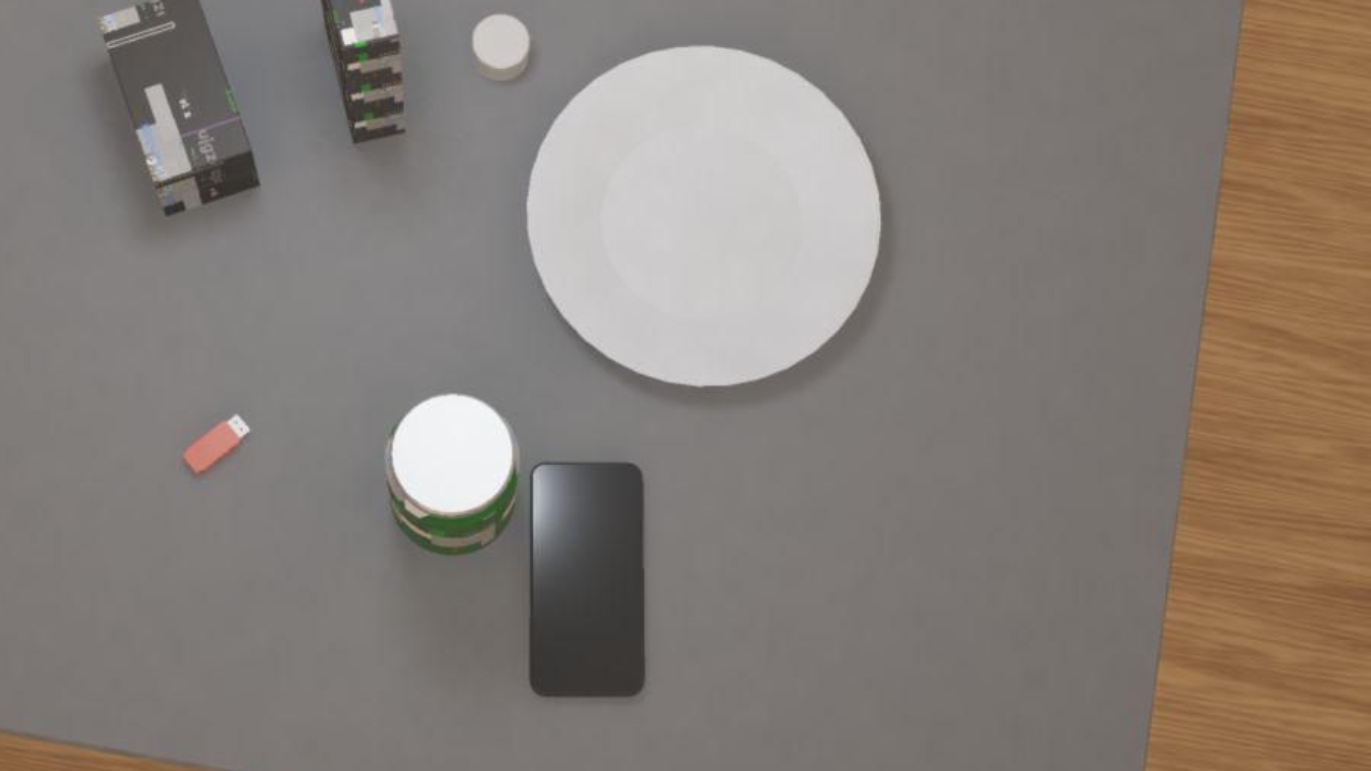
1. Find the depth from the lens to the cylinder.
1.87m
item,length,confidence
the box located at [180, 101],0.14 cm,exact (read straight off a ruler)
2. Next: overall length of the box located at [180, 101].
0.14 cm can't be right. It looks like about 0.14m.
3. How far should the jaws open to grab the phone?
0.08m
